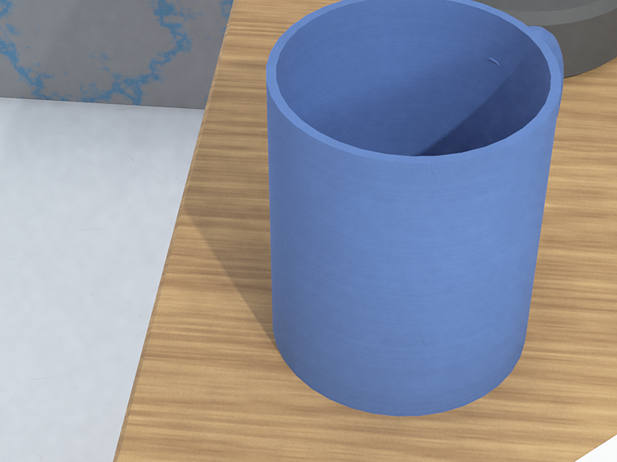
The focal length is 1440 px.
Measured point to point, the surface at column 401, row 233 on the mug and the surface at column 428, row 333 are 0.042m apart.
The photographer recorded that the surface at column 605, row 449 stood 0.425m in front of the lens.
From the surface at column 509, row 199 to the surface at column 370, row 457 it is 0.09m.
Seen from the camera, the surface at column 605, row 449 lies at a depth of 0.425m.
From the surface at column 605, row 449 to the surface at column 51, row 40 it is 1.282m.
